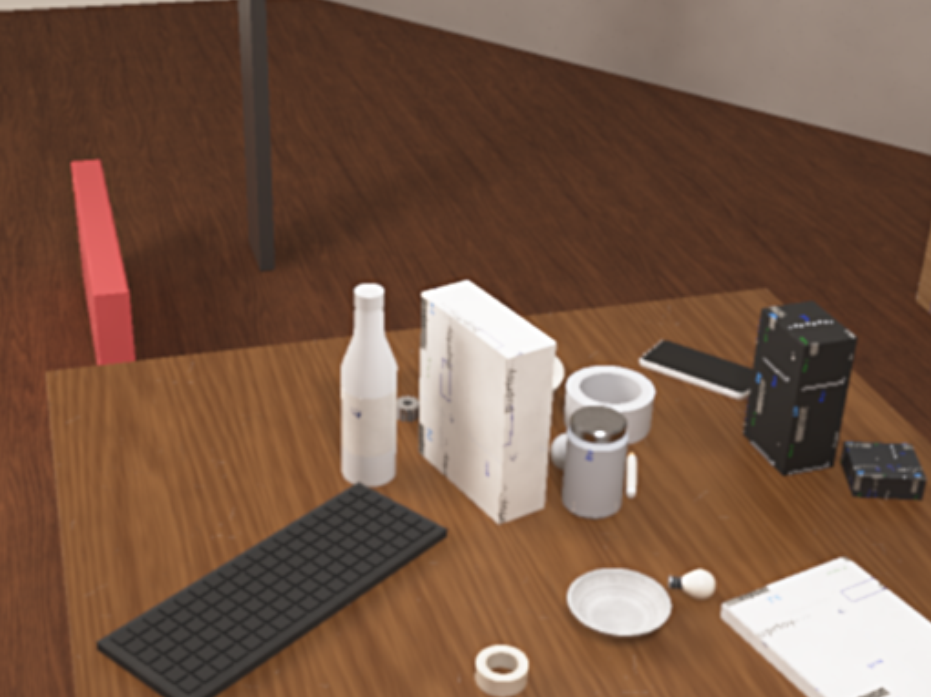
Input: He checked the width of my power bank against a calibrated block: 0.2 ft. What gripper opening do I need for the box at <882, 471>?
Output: Approx. 0.3 ft.
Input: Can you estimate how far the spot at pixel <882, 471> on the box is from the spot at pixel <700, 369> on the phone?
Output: Approx. 1 ft.
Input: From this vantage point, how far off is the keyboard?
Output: Approx. 4.6 ft.
